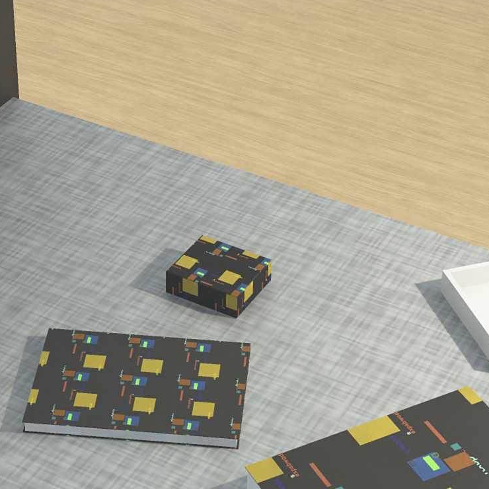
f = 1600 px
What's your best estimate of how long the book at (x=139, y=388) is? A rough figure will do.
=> 0.2 meters
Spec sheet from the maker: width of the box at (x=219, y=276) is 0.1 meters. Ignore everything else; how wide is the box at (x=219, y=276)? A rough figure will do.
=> 0.1 meters
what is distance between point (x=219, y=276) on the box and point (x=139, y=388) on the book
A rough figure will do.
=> 0.2 meters
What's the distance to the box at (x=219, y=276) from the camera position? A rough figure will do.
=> 1.8 meters
